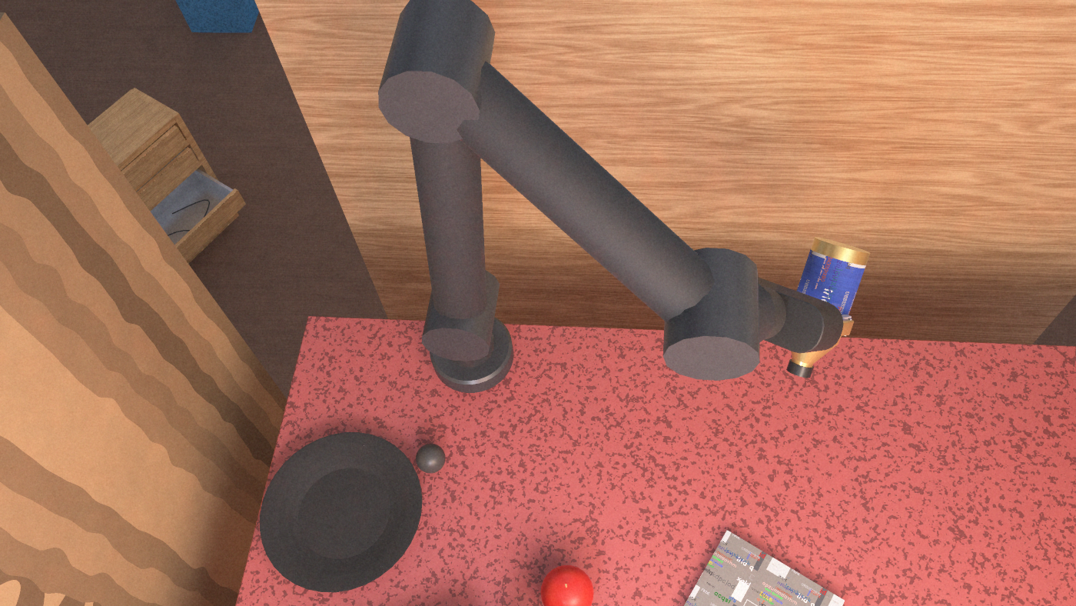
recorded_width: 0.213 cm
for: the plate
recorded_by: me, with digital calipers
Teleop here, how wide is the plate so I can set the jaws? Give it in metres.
Roughly 0.213 m. The 0.213 cm figure must have the wrong number or unit.
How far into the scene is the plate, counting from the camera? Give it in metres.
I'd say 1.16 m.
